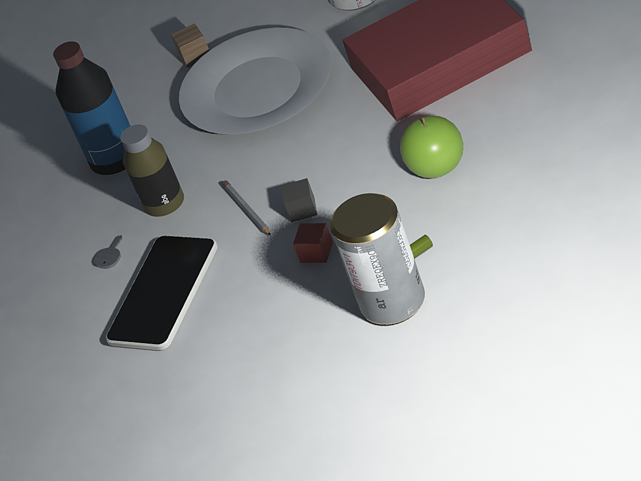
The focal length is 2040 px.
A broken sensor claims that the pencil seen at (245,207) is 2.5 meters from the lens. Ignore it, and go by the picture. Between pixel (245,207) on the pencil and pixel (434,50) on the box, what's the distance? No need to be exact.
Around 0.3 meters.

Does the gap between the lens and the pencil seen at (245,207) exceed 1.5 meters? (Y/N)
Y

